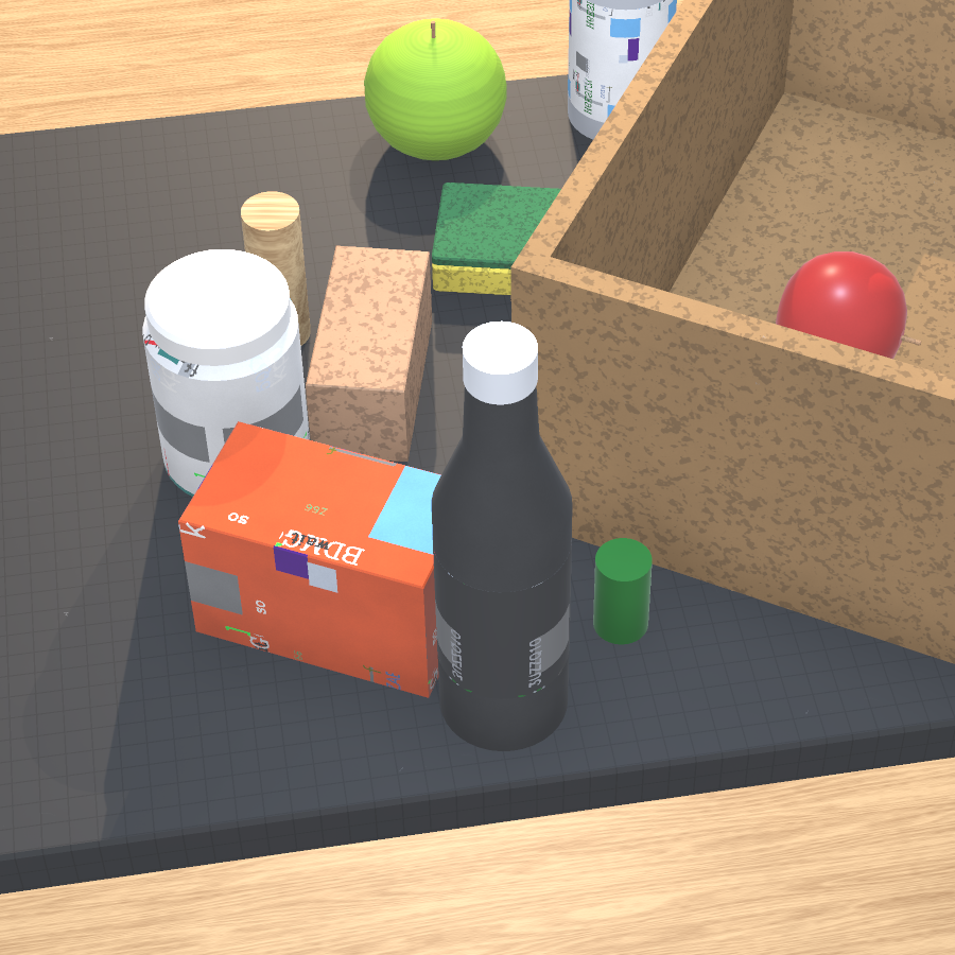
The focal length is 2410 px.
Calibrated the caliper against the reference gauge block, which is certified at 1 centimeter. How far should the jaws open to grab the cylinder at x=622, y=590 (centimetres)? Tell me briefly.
roughly 2.6 centimeters
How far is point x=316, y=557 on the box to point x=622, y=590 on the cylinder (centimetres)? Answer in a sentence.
I'd say 14.5 centimeters.
